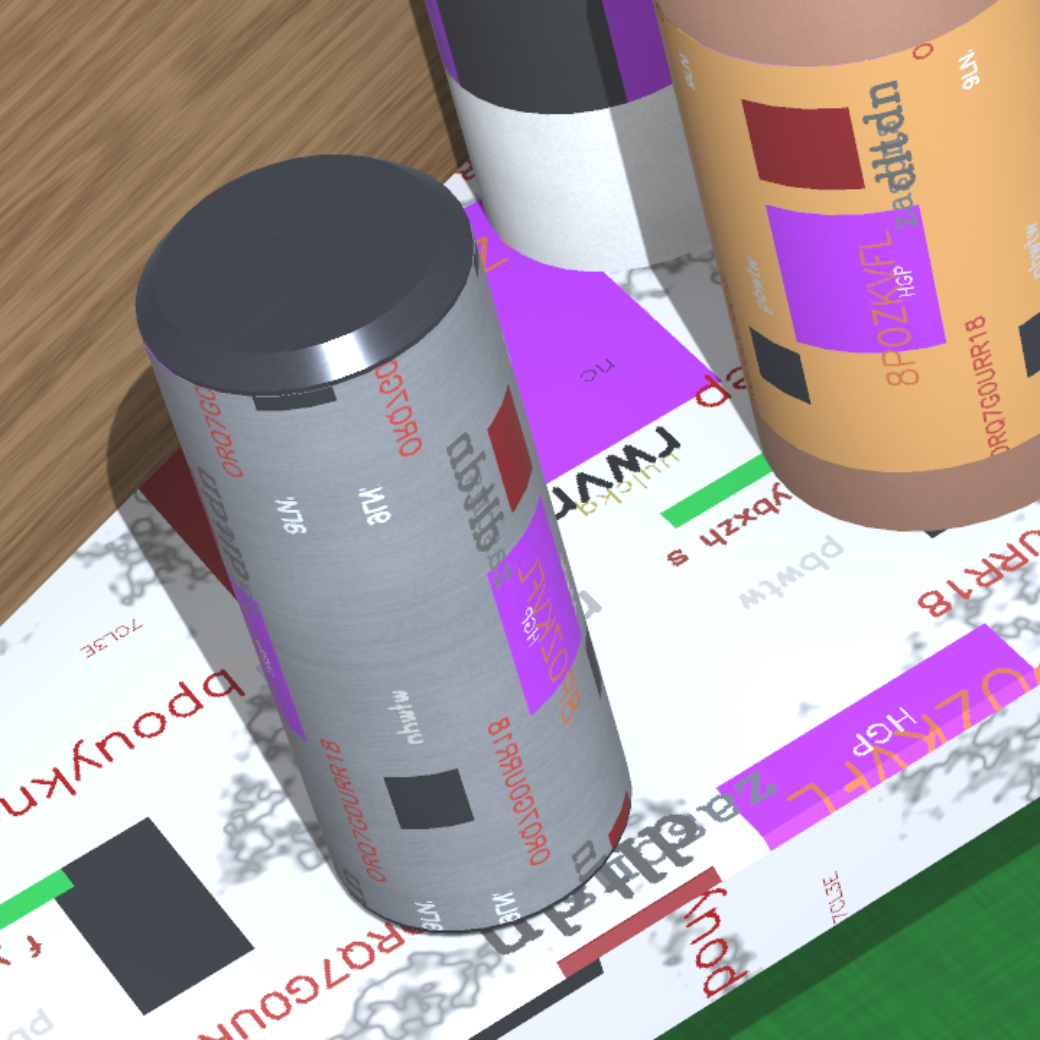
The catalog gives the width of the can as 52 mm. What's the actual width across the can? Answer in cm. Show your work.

Physical size ≈ 5.2 cm (given)
No estimate is needed, so the answer is 5.2 cm.
